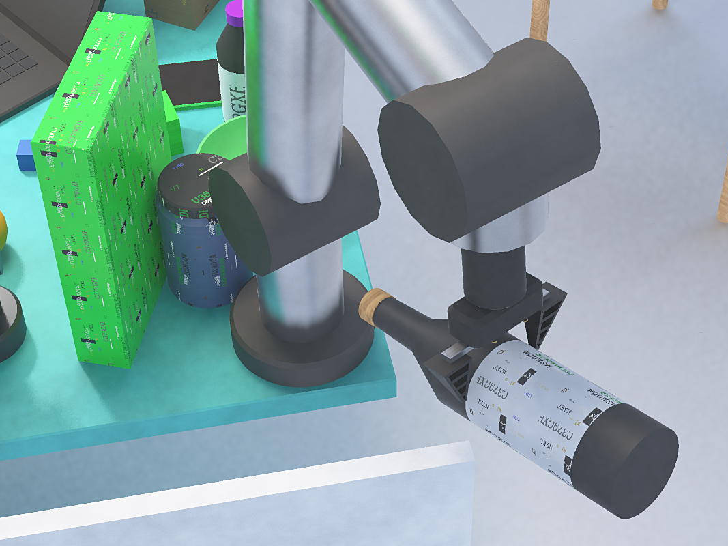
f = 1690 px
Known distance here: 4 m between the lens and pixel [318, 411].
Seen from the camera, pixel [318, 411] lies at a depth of 4 m.
